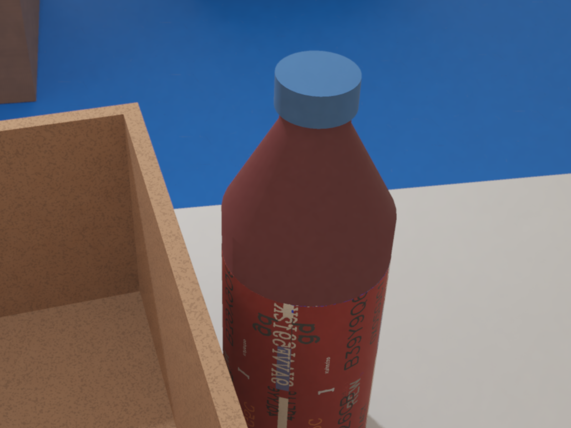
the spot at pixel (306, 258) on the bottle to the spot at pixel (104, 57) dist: 166.9 centimetres
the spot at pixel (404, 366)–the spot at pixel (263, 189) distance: 18.4 centimetres
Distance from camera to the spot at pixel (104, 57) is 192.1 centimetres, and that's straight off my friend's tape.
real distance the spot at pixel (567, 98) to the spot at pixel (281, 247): 165.4 centimetres
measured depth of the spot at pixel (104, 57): 192.1 centimetres
